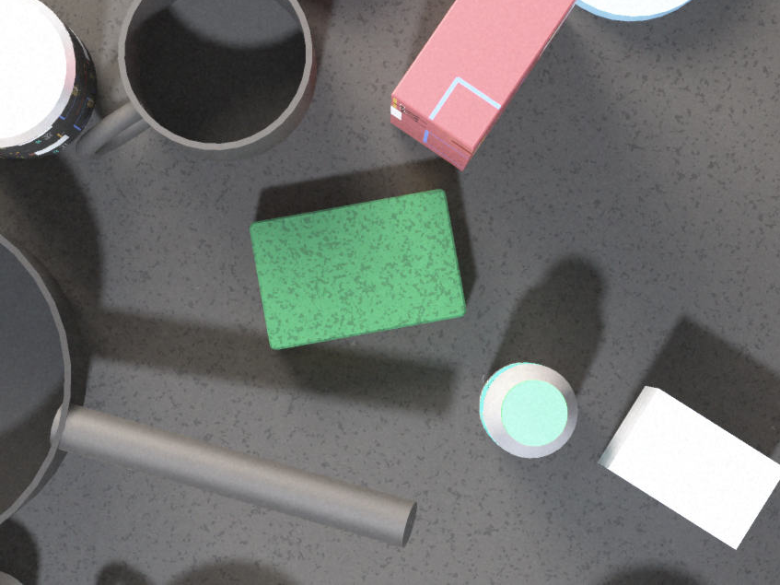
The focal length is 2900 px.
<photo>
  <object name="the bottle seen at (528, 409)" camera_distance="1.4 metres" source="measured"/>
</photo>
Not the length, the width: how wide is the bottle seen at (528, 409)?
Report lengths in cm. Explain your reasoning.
Depth ≈ 140.0 cm, as given
Endpoints: (479, 409), (576, 409)
Span in the image = 576 − 479 = 97 px
Actual span = depth × span in the image / focal length = 140.0 × 97 / 2900 = 4.7 cm
